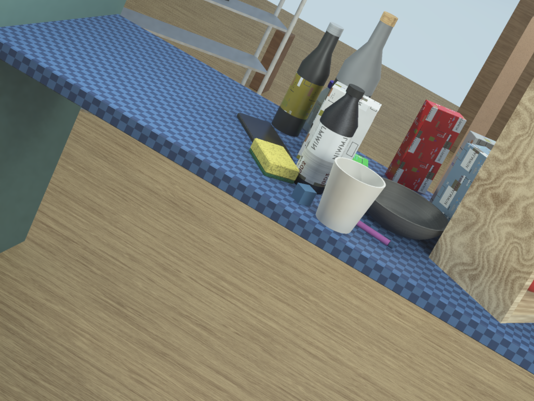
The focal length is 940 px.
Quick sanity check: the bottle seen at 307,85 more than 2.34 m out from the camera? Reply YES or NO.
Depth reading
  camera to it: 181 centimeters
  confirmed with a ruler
NO
